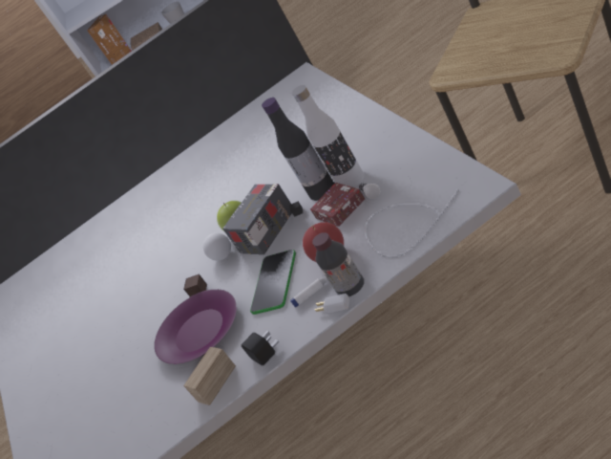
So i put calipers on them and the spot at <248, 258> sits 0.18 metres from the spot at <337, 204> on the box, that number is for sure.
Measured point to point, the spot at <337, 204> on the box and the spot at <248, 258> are 0.18 metres apart.
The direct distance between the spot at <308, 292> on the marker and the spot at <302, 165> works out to 0.24 metres.
